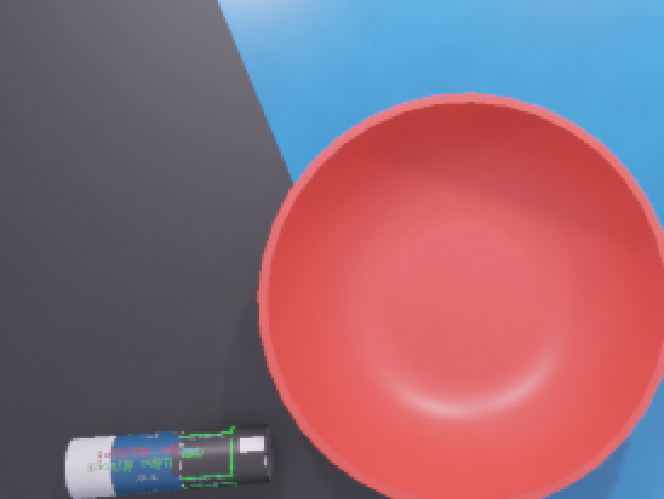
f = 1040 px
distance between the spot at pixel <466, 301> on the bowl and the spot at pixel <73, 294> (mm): 147
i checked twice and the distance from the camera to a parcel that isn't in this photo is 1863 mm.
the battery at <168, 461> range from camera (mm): 373
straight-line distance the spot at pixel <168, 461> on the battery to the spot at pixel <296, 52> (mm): 159
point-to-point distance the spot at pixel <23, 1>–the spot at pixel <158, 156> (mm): 80
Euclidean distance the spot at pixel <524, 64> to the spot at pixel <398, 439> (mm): 150
